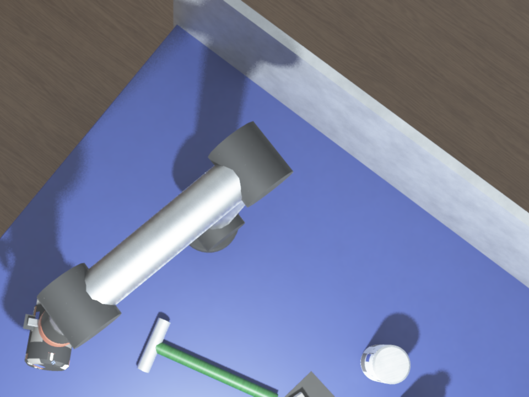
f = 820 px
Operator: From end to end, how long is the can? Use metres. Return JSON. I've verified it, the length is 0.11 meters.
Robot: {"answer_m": 0.11}
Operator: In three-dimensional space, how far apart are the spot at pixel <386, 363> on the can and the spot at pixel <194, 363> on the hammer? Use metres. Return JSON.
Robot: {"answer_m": 0.41}
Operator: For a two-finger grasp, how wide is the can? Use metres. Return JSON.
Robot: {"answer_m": 0.08}
